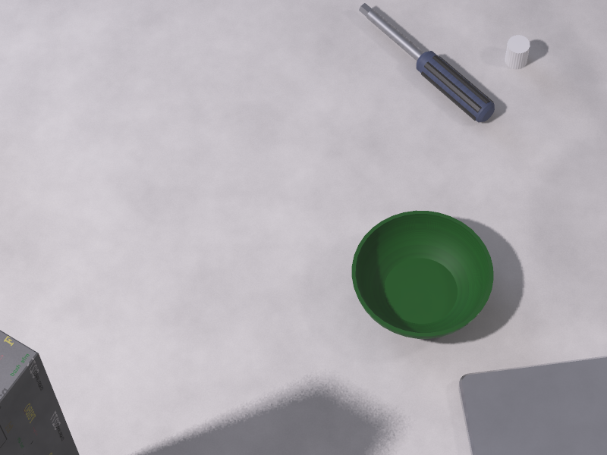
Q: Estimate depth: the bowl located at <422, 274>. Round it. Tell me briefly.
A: Somewhere near 124 cm.
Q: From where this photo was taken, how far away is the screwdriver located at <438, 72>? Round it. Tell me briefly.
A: Roughly 132 cm.
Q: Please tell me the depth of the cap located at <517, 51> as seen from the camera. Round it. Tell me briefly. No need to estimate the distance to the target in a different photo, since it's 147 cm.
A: 132 cm or so.
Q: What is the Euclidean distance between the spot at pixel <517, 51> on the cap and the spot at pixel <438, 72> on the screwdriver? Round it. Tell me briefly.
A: ~7 cm
